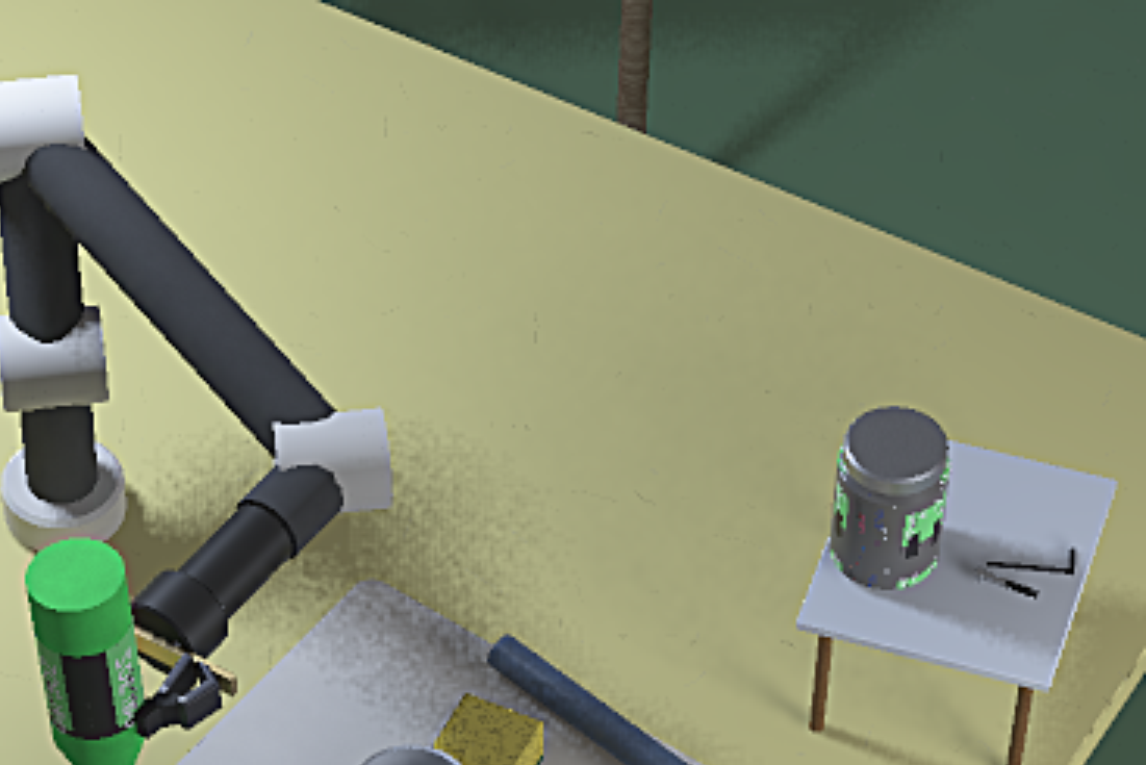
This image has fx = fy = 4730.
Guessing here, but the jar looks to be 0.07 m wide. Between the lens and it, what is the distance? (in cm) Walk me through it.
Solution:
True size ≈ 7.0 cm
Edges: (834, 491), (945, 505)
Apparent size = sqrt((945 - 834)^2 + (505 - 491)^2) = 112 px
Depth = focal length * true size / apparent size = 4730 * 7.0 / 112 = 295.6 cm
